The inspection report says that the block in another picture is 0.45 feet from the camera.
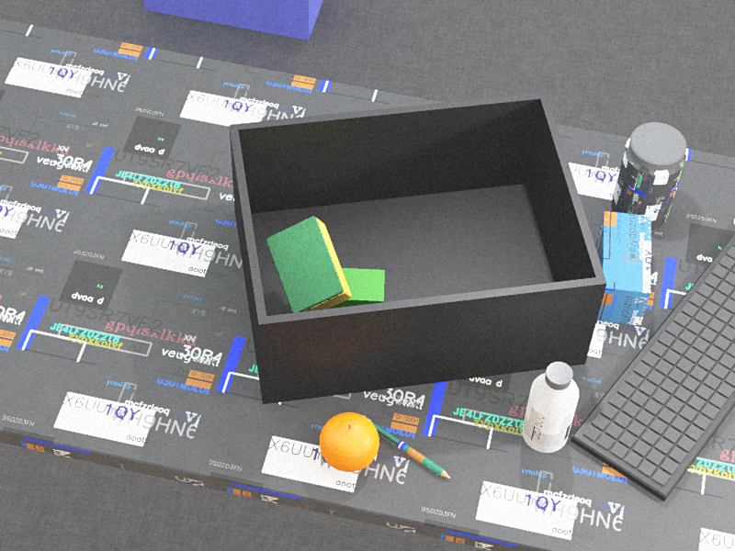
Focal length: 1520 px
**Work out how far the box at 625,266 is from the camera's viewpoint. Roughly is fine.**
approx. 6 feet

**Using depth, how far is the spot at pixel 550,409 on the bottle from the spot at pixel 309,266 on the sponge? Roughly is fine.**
approx. 1 foot

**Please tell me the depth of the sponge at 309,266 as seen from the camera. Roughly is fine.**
approx. 6 feet

